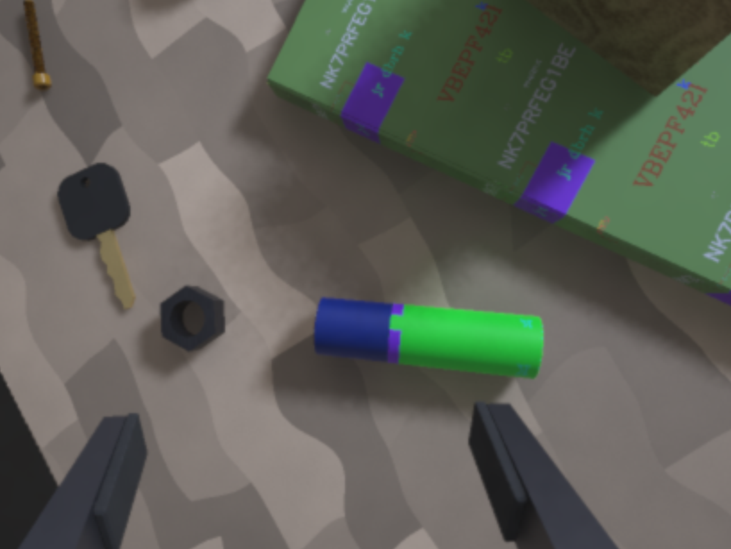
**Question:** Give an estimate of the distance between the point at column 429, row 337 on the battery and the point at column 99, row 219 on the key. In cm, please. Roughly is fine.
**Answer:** ~12 cm

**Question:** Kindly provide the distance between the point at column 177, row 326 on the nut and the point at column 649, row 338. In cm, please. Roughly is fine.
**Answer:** About 15 cm, straight-line.

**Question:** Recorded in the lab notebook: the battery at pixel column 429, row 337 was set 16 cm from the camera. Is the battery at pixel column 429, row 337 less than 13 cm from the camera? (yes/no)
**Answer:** No.

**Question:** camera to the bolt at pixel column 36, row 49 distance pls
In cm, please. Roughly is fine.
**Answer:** 19 cm.

